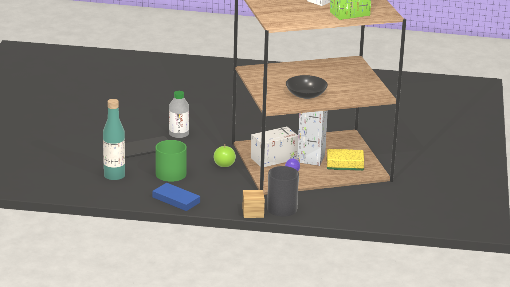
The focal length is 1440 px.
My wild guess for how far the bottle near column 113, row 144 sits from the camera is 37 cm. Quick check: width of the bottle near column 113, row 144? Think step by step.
Distance from the camera ≈ 398.7 cm
Edges: (103, 139), (124, 139)
Span in pixels = 124 - 103 = 21 px
Actual span = distance from the camera × span in pixels / focal length = 398.7 × 21 / 1440 = 5.8 cm
